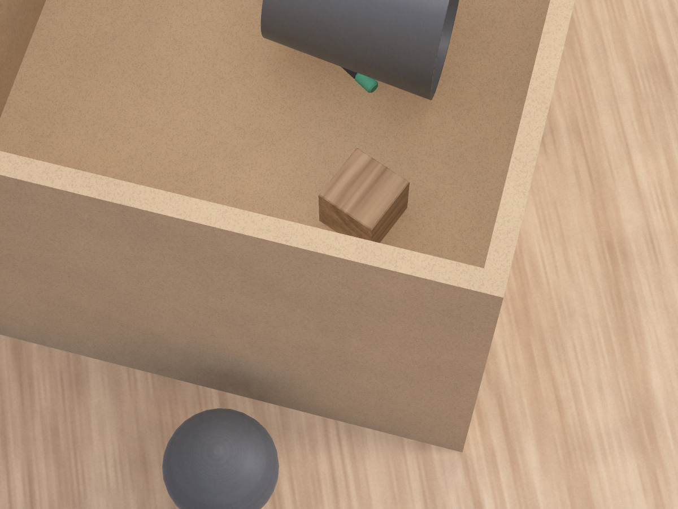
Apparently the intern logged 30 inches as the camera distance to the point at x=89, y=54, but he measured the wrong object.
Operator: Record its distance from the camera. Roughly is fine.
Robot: 35 inches.
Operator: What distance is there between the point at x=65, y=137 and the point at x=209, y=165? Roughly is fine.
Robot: 3 inches.
